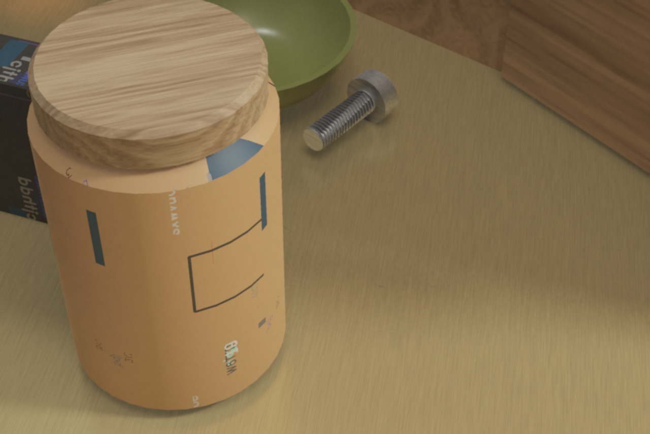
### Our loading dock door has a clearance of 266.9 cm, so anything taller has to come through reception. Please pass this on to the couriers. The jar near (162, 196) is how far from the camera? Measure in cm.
34.9 cm.

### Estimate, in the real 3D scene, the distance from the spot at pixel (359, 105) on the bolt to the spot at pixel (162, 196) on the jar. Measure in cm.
19.7 cm.

